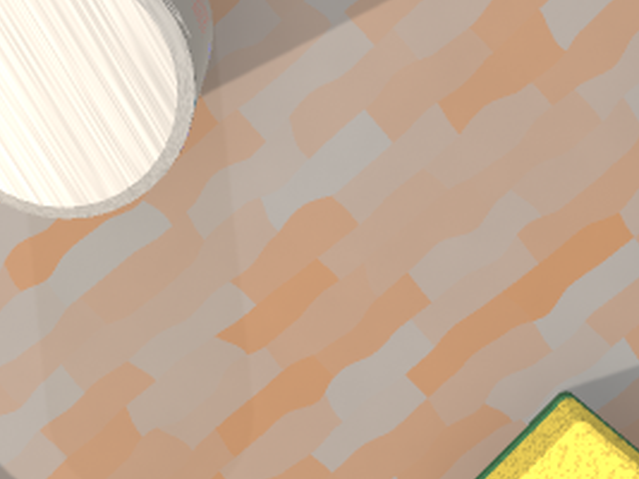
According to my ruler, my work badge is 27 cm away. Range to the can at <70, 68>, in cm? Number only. 33.7
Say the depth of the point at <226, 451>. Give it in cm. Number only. 49.8
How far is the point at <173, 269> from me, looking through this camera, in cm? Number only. 47.9
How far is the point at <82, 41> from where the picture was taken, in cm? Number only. 33.6
